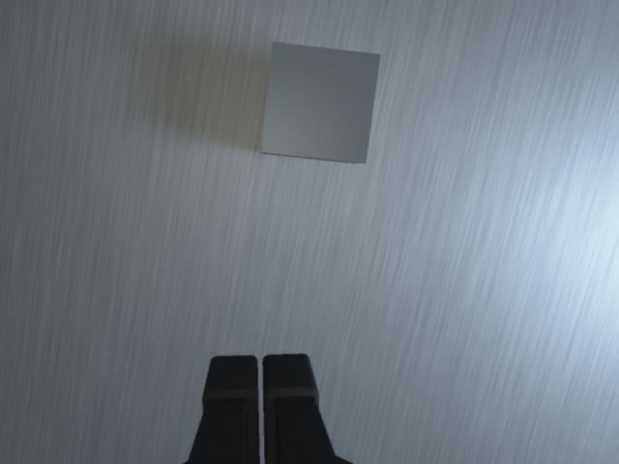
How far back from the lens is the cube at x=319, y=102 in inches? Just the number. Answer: 5.8
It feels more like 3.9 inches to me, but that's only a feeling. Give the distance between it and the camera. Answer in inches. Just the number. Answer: 5.8
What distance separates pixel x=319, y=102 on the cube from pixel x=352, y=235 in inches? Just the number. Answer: 2.3
